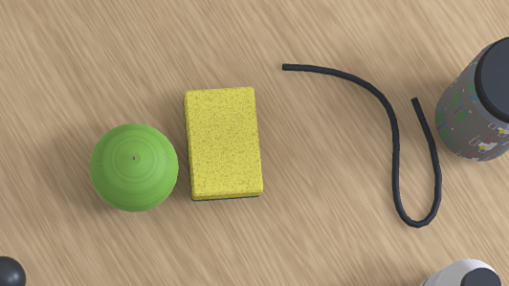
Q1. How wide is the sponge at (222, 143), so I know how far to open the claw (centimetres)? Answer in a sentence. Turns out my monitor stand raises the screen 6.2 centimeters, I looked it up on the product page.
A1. The width of the sponge at (222, 143) is 6.3 centimeters.

